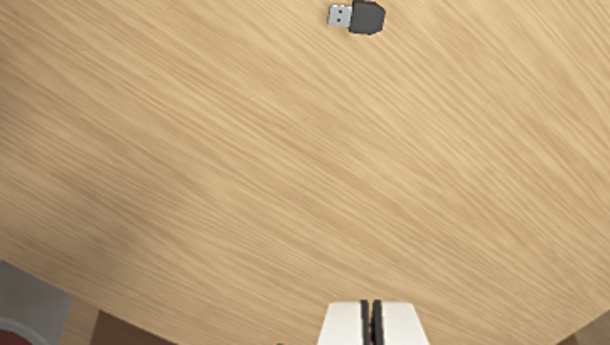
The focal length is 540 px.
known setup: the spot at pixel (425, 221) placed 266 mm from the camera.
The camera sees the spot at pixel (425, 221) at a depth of 266 mm.
